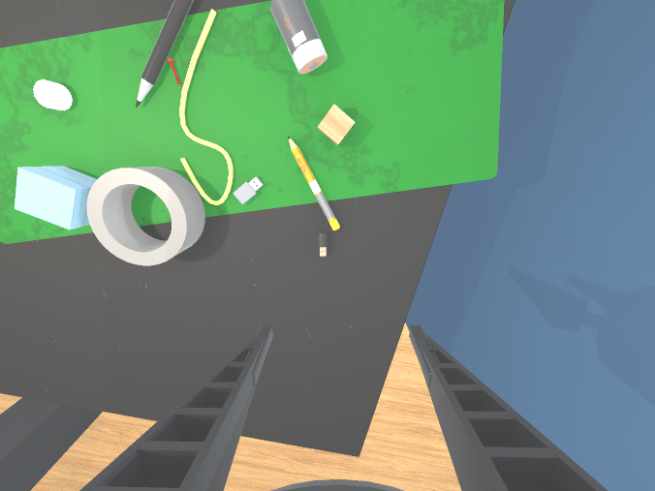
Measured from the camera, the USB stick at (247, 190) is 34.7 cm away.
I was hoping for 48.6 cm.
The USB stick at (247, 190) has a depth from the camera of 34.7 cm.
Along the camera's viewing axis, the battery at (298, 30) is 27.9 cm out.
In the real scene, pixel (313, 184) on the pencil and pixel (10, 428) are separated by 155.1 cm, point to point.
